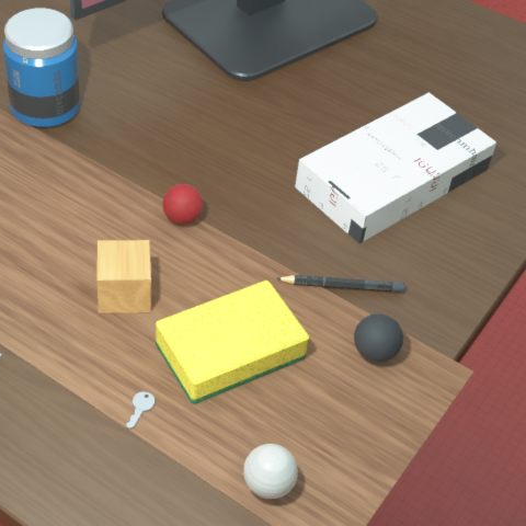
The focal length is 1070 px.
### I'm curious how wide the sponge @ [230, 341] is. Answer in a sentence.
It's about 7.9 centimetres across.

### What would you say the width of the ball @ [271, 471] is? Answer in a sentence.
That'd be about 4.2 centimetres.

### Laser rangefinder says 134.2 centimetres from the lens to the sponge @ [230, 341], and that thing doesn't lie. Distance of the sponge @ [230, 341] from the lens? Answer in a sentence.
The camera is 134.2 centimetres from the sponge @ [230, 341].

